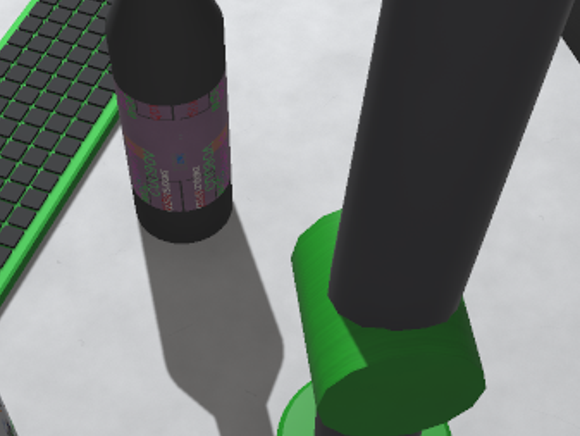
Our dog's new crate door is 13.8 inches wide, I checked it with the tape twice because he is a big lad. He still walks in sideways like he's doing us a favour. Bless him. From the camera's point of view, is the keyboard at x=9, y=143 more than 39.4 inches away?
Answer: no
